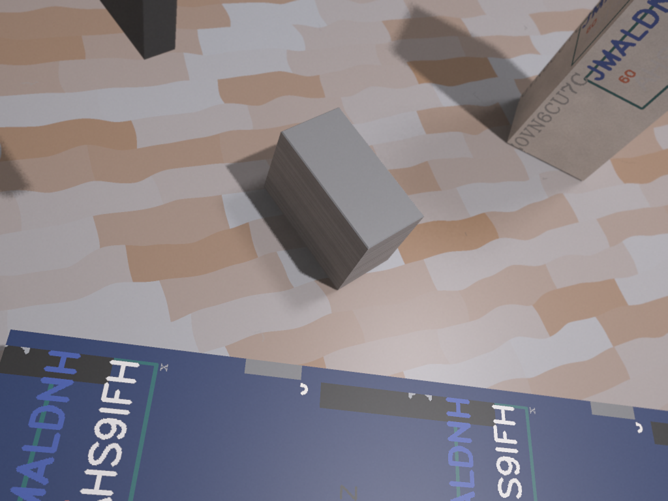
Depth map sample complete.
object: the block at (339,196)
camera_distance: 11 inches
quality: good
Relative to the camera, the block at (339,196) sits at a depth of 11 inches.
